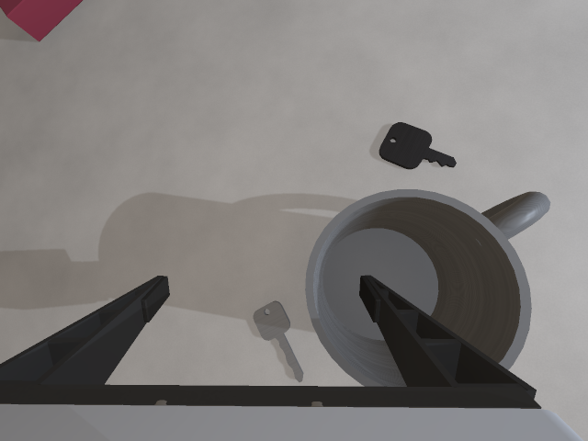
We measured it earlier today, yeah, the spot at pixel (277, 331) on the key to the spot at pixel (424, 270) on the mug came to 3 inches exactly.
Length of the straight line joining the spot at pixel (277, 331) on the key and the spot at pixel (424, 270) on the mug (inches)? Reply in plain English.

Straight-line distance, the spot at pixel (277, 331) on the key to the spot at pixel (424, 270) on the mug: 3 inches.

